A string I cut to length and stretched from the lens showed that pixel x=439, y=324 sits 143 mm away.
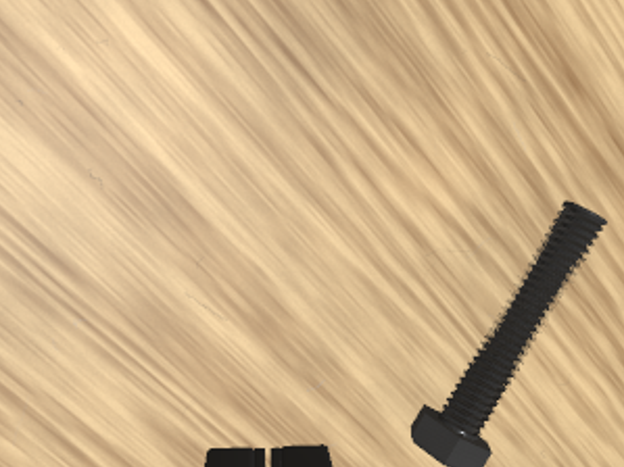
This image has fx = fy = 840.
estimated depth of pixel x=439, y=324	143 mm
